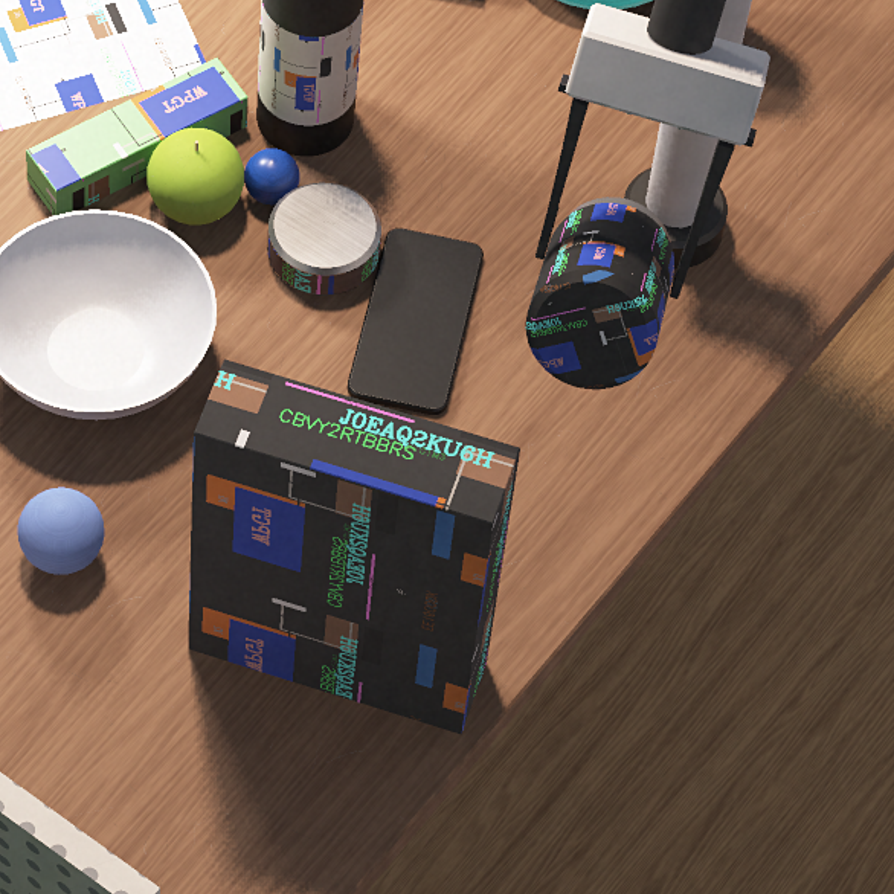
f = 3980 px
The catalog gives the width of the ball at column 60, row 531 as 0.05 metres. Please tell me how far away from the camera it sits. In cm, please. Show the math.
Real size = 5.0 cm (your figure)
Edges: (19, 531), (102, 531)
Size in the image = 102 - 19 = 83 px
Depth = focal length * real size / size in the image = 3980 * 5.0 / 83 = 239.8 cm
